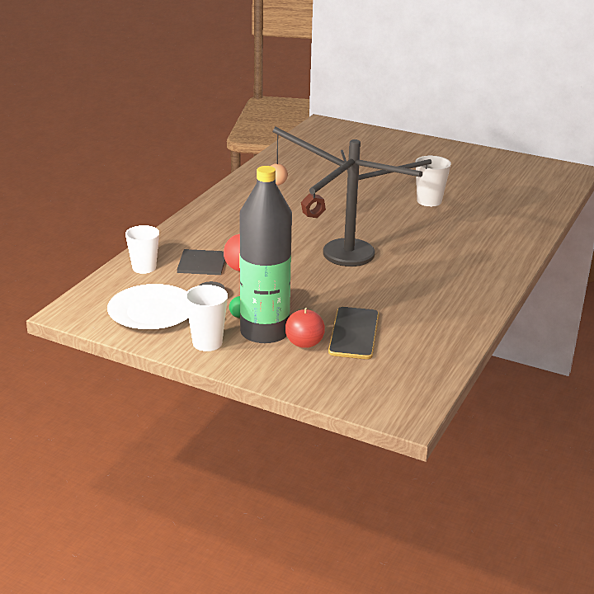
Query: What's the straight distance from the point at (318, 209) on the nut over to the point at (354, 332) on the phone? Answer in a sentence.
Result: Between the point at (318, 209) on the nut and the point at (354, 332) on the phone, the distance is 25 cm.
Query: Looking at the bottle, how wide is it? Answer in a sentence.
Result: The span of the bottle from edge to edge is 8 cm.
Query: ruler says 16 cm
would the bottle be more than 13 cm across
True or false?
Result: true
